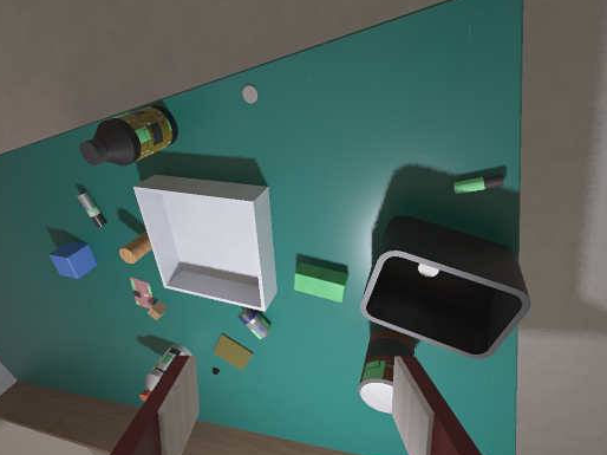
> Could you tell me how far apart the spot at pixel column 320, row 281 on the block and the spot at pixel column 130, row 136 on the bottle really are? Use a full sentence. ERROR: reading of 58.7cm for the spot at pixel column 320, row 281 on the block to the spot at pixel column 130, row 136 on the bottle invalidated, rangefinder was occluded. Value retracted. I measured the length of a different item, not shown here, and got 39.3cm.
The spot at pixel column 320, row 281 on the block and the spot at pixel column 130, row 136 on the bottle are 33.5cm apart.
